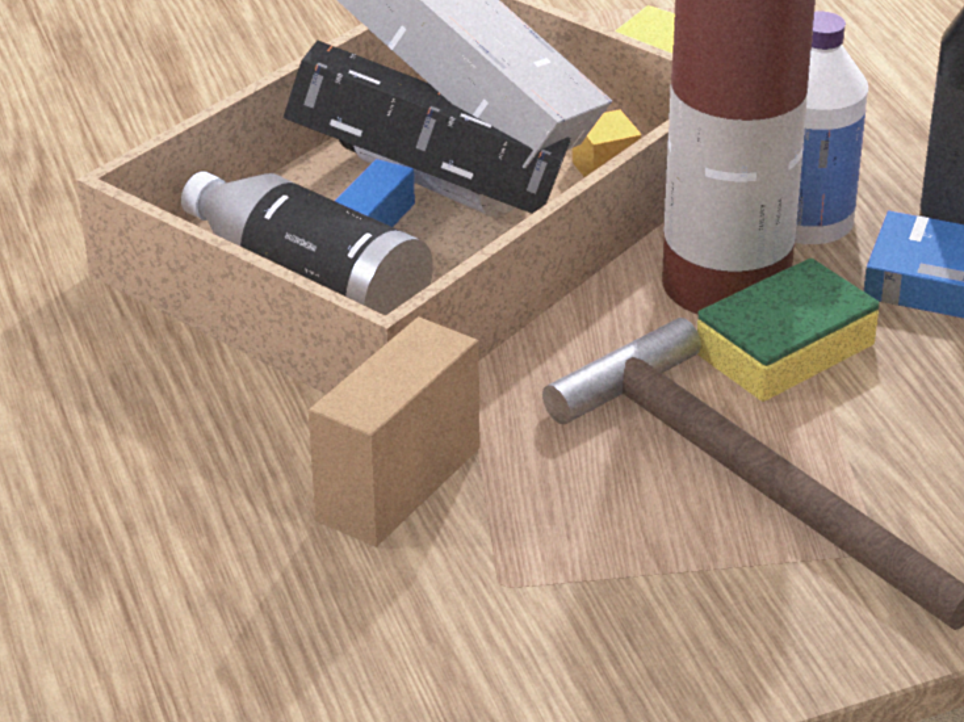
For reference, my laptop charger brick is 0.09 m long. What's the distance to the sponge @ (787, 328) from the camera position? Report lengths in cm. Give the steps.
Actual span ≈ 11.2 cm
Edges: (712, 366), (862, 290)
Apparent span = √((862 - 712)² + (366 - 290)²) = 168 px
Focal length ≈ 2220 px
Depth = focal length · actual span / apparent span = 2220 · 11.2 / 168 = 148.0 cm
